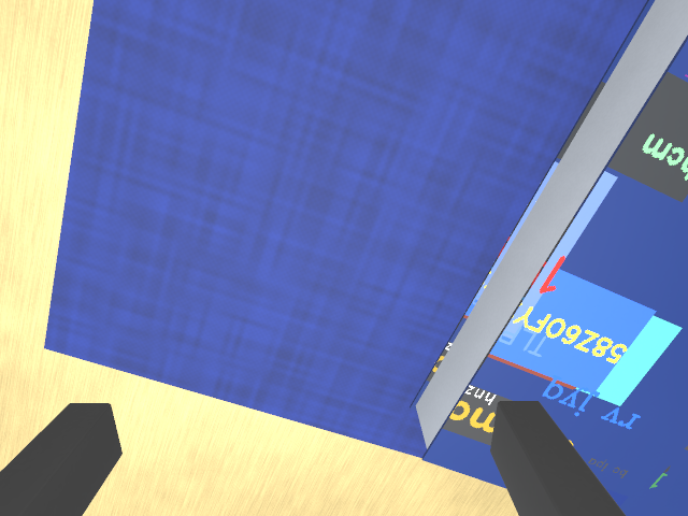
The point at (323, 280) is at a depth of 13.9 centimeters.
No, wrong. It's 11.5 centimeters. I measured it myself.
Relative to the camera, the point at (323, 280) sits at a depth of 11.5 centimeters.
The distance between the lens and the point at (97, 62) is 9.6 centimeters.
